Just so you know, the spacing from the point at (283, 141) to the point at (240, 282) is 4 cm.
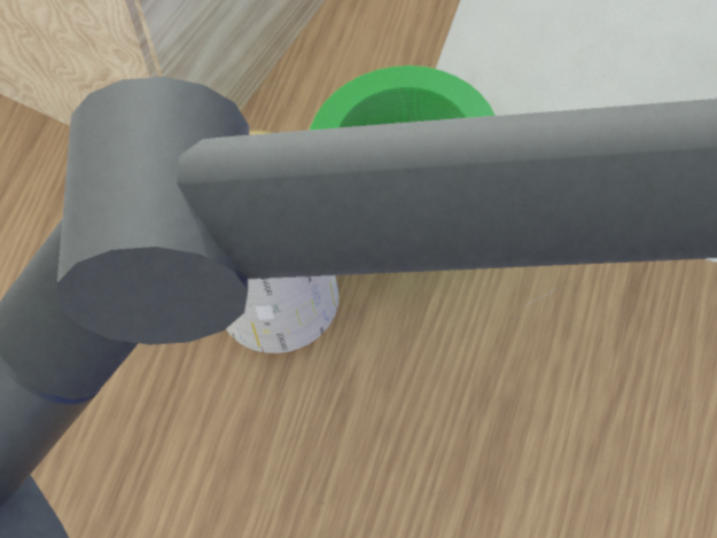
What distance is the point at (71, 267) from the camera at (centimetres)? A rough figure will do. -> 44
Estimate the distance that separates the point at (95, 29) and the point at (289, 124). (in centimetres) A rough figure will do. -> 13
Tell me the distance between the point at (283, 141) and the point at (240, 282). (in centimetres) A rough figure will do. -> 4
